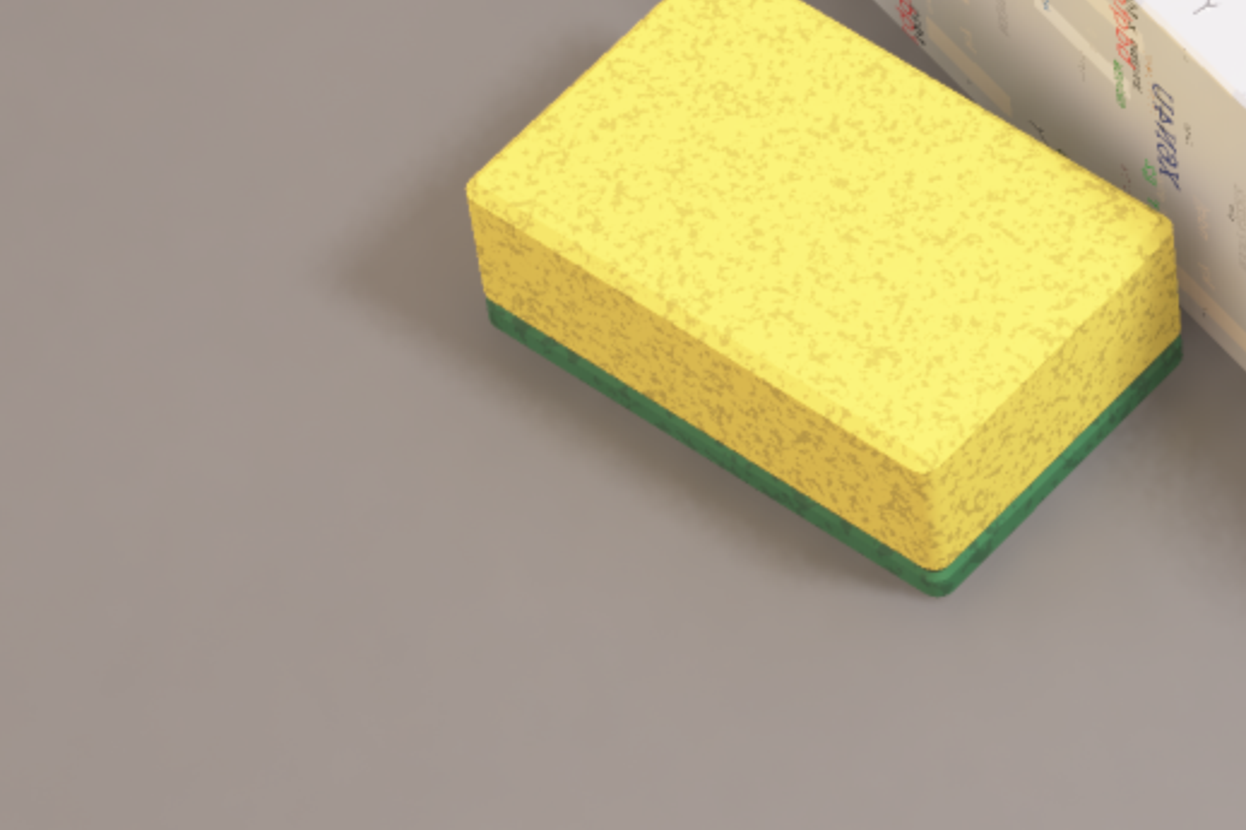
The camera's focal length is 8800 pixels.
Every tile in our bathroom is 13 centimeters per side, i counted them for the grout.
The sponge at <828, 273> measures 7 centimeters across.
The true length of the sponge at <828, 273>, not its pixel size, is 10 centimeters.
